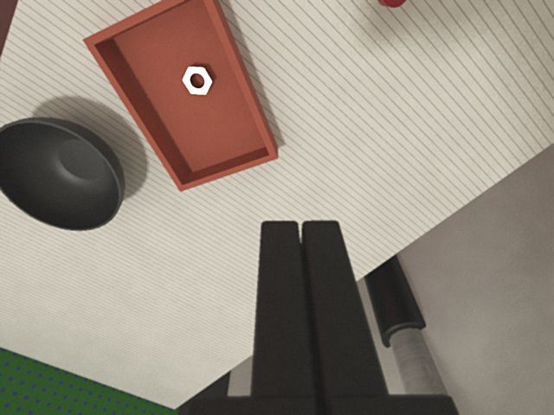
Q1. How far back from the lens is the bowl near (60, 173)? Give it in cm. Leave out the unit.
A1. 40.7

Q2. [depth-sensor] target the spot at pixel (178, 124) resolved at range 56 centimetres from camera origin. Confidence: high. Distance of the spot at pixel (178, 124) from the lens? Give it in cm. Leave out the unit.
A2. 56

